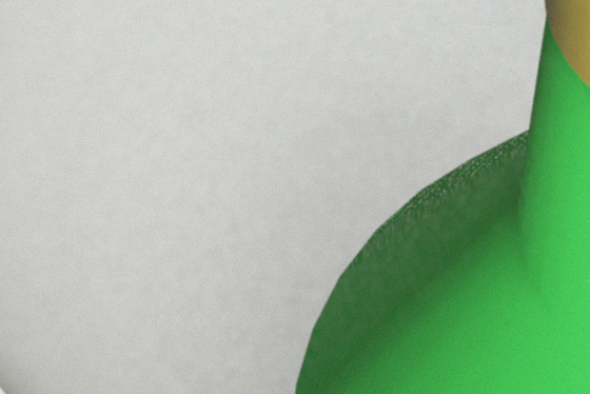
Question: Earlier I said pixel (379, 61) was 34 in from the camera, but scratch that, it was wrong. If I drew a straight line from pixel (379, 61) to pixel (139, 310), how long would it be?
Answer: 2.1 in

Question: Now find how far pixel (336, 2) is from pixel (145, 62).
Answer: 1.2 in

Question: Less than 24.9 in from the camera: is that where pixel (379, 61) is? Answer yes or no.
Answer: no

